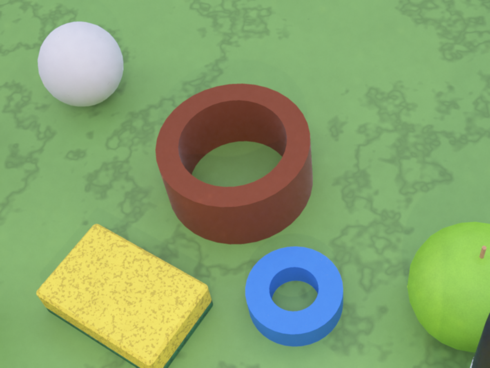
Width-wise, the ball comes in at 65 mm.
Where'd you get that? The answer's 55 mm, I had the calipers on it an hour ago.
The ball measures 55 mm across.
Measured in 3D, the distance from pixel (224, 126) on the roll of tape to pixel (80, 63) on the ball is 100 mm.
